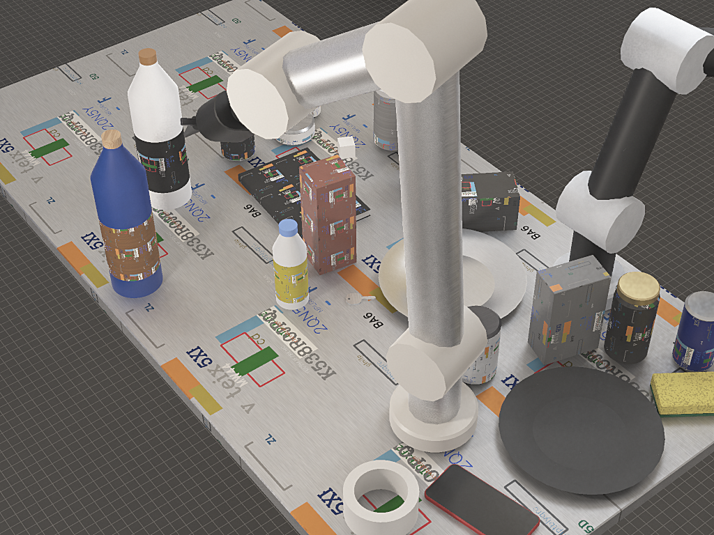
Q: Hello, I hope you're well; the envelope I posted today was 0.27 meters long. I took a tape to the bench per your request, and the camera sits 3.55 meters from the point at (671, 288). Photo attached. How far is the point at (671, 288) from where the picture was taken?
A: It's 3.55 meters.
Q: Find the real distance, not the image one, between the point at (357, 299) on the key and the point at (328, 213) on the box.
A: 0.18 meters
